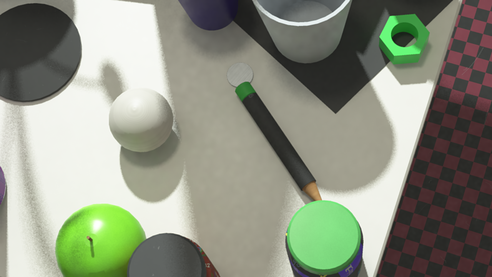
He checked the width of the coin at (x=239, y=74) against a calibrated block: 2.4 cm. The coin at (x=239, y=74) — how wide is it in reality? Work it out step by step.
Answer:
Actual span = 2.4 cm (from the question)
There's nothing to calculate: the width is 2.4 cm.
